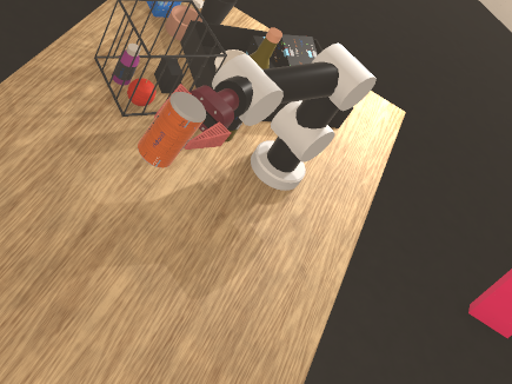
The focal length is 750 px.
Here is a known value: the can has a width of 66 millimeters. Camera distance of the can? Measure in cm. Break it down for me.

Physical size = 6.6 cm (your figure)
Endpoints: (155, 119), (186, 140)
Apparent size = sqrt((186 - 155)^2 + (140 - 119)^2) = 37 px
Distance from the camera = focal length * physical size / apparent size = 750 * 6.6 / 37 = 133.8 cm
